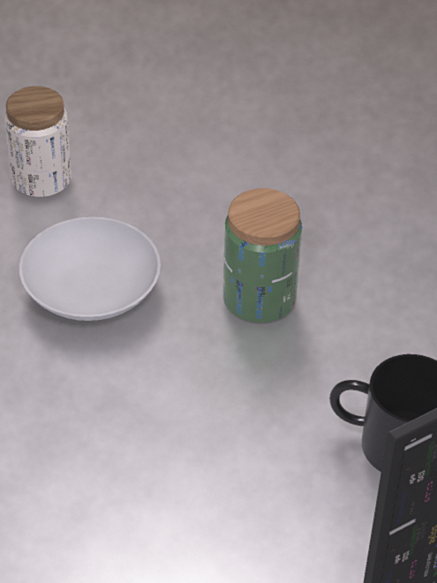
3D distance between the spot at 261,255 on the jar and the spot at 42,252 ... 0.26 m.
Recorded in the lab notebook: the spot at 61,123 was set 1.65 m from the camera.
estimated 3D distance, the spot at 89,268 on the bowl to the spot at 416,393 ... 0.39 m.
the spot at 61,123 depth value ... 1.65 m.
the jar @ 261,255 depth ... 1.5 m.
